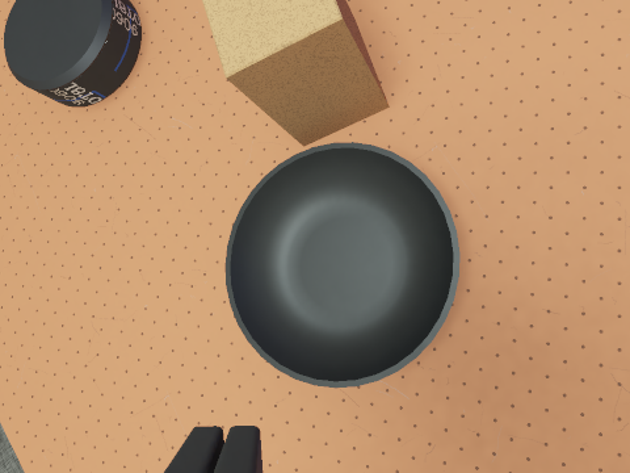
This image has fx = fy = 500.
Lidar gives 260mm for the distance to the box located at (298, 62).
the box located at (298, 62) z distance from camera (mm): 260
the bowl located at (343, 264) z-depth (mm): 324
